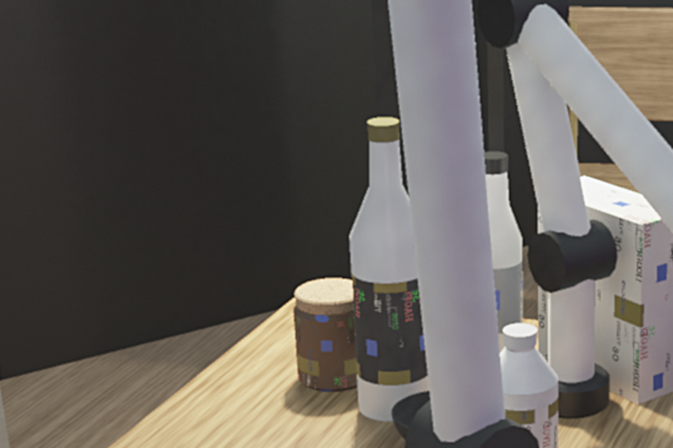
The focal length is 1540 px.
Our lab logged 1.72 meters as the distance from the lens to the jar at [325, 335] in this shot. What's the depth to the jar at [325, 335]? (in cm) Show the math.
Depth = 172.0 cm (given)
There's nothing to calculate: the depth is 172.0 cm.
